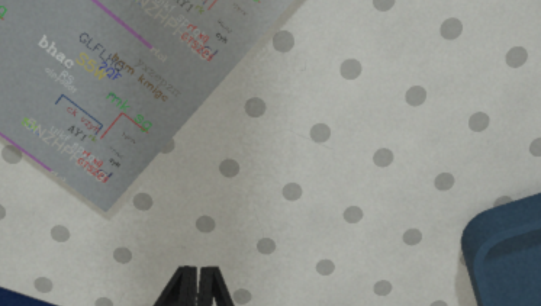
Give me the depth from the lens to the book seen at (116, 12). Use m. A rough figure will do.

0.34

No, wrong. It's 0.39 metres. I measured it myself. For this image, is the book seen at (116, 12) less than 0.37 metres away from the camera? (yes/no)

No.

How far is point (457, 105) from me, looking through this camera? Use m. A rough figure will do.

0.42

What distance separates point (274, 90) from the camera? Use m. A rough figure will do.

0.42

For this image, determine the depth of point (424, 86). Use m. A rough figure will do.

0.42

